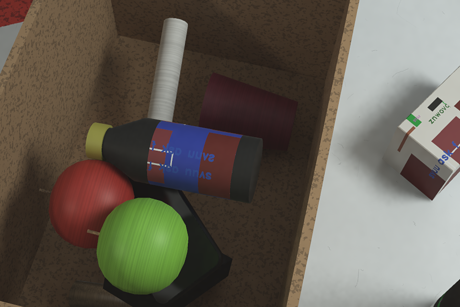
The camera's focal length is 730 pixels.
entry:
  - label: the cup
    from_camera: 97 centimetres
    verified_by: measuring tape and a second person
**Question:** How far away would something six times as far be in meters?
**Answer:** 5.82 m

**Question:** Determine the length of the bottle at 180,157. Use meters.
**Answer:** Approximately 0.188 m

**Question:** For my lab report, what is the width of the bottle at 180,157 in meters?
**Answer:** Approximately 0.069 m

